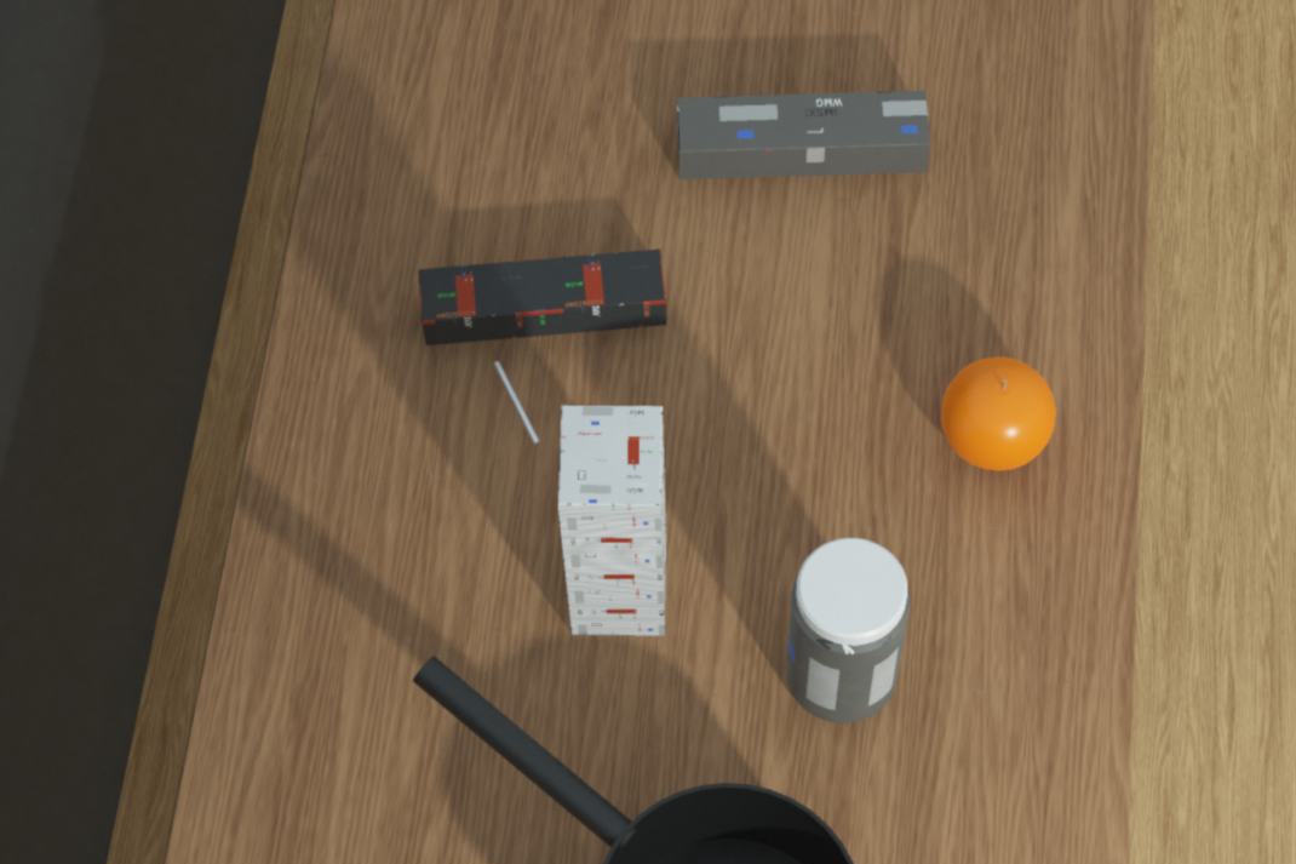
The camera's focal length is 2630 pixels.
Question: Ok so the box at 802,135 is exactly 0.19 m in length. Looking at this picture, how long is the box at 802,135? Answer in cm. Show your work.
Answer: Real size = 19.0 cm (from the question)
So the length is 19.0 cm.
